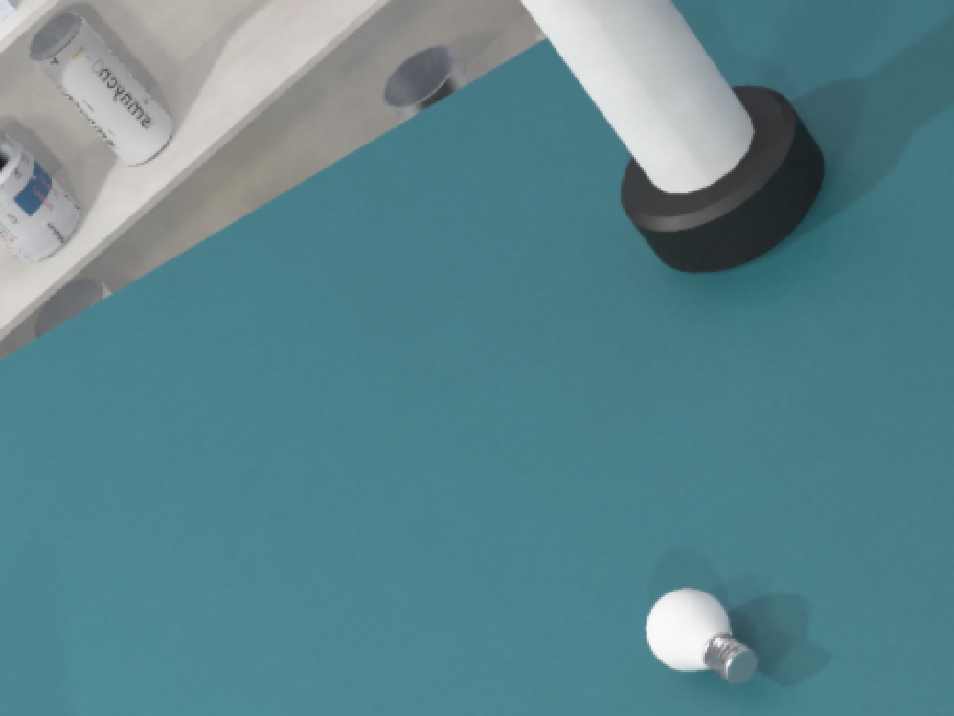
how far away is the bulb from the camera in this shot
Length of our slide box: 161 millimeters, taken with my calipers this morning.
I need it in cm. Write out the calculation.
Actual size ≈ 4.1 cm
Edge pixels: (659, 600), (742, 683)
Apparent size = √((742 − 659)² + (683 − 600)²) = 117 px
Focal length ≈ 2350 px
Depth = focal length × actual size ÷ apparent size = 2350 × 4.1 ÷ 117 = 82.4 cm
